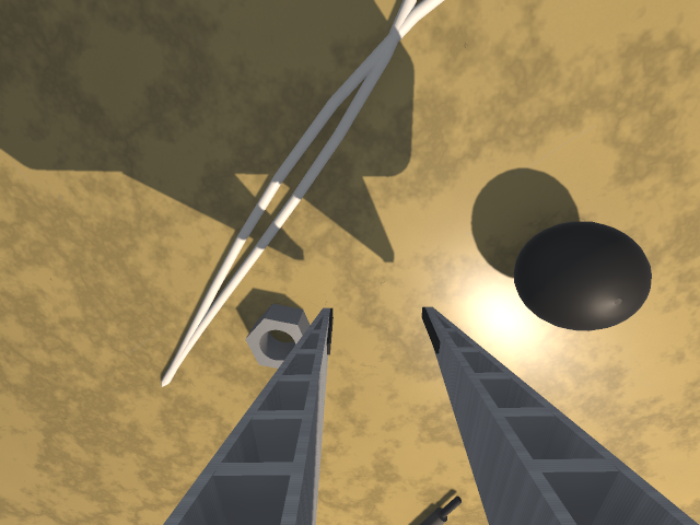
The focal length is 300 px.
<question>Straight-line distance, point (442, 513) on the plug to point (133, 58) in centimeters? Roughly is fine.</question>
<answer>28 centimeters.</answer>
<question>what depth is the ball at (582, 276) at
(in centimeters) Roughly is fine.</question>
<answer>9 centimeters.</answer>
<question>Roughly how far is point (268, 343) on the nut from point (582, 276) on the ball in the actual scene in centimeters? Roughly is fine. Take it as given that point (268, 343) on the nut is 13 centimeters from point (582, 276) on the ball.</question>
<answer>13 centimeters.</answer>
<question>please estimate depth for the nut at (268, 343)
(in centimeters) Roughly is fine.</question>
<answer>15 centimeters.</answer>
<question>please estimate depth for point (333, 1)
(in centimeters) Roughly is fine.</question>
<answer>10 centimeters.</answer>
